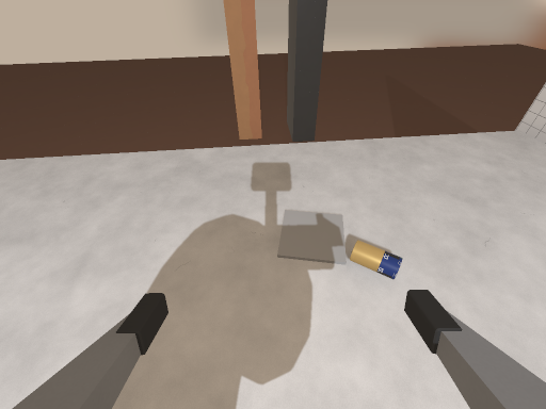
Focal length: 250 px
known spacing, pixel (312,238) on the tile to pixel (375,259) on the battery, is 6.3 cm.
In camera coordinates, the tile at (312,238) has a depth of 25.6 cm.
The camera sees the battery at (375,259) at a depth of 21.8 cm.
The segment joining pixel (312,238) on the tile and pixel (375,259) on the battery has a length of 6.3 cm.
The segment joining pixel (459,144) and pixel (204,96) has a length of 202.1 cm.
